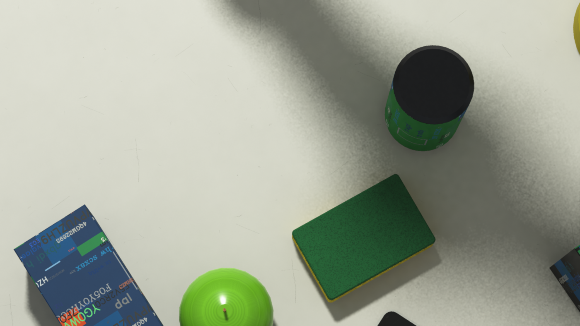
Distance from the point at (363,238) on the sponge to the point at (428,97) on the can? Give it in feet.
0.5
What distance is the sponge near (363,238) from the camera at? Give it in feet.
4.6
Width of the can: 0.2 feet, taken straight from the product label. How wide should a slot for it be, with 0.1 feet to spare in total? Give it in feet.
0.3
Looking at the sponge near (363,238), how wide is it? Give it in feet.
0.2
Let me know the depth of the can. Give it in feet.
4.2
